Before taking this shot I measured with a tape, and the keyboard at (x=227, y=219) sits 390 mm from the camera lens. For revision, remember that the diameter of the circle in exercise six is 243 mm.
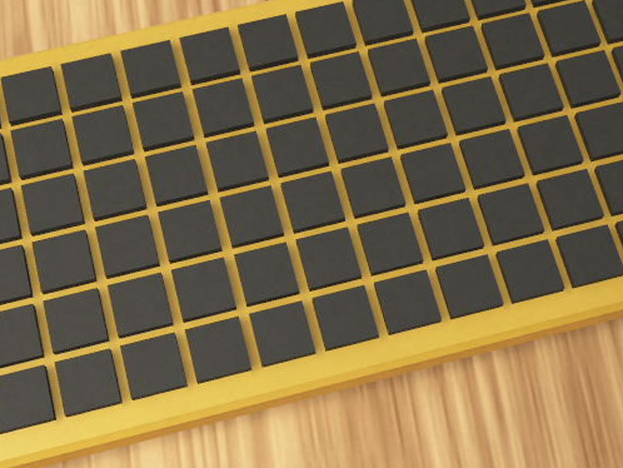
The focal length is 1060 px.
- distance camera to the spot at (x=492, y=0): 423 mm
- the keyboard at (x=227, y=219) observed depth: 390 mm
